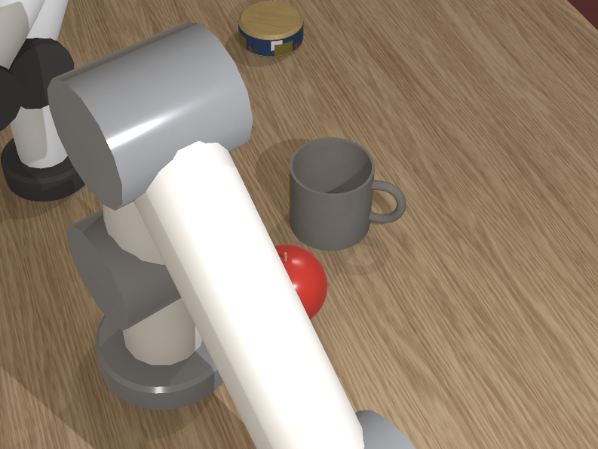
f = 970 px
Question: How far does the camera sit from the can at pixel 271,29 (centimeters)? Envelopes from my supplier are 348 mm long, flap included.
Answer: 123.3 cm

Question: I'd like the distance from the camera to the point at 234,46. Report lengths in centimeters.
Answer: 126.5 cm

